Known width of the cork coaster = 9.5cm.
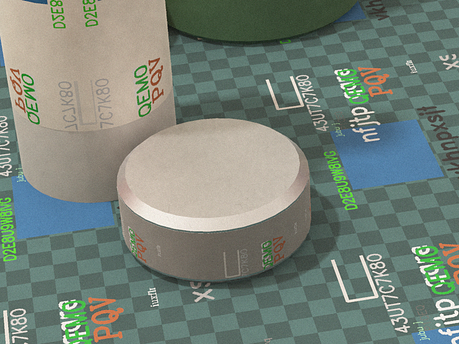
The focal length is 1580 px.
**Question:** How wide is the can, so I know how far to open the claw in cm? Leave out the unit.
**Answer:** 8.3

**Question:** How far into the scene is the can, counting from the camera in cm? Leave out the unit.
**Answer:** 67.2

